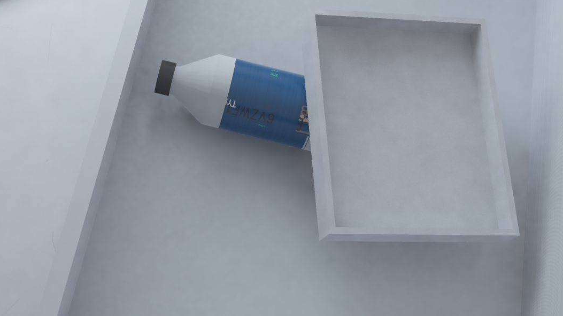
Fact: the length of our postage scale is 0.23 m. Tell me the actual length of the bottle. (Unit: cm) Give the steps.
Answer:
Depth ≈ 91.0 cm
Edges: (157, 76), (307, 113)
Span in the image = √((307 - 157)² + (113 - 76)²) = 154 px
Focal length ≈ 1050 px
Physical span = depth · span in the image / focal length = 91.0 · 154 / 1050 = 13.3 cm
